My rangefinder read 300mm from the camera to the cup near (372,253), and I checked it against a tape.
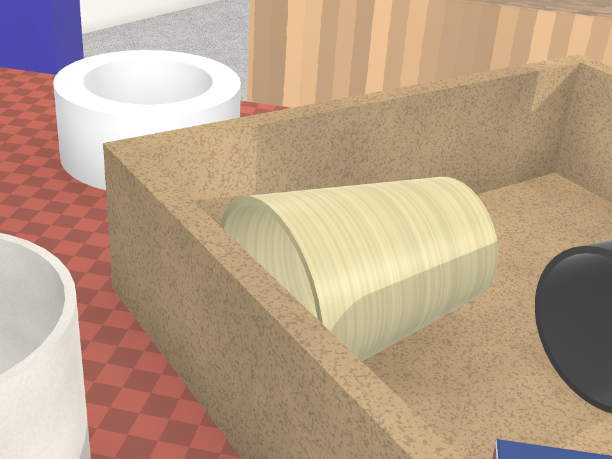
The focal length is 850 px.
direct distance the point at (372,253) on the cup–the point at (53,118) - 316mm
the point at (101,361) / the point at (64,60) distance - 1067mm
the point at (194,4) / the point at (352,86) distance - 2266mm
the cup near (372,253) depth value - 300mm
